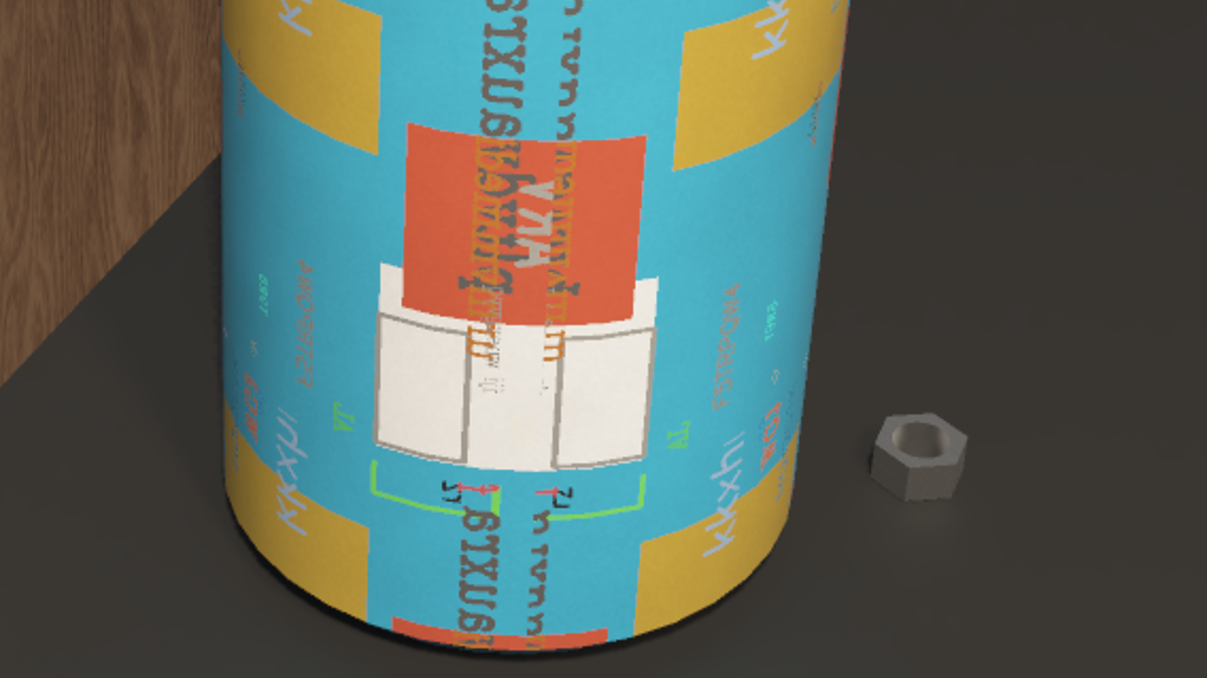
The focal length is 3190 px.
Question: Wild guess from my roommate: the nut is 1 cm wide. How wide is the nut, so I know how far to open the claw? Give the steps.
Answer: Distance ≈ 48.6 cm
Endpoints: (874, 456), (963, 456)
Size in pixels = 963 - 874 = 89 px
Actual size = distance × size in pixels / focal length = 48.6 × 89 / 3190 = 1.4 cm
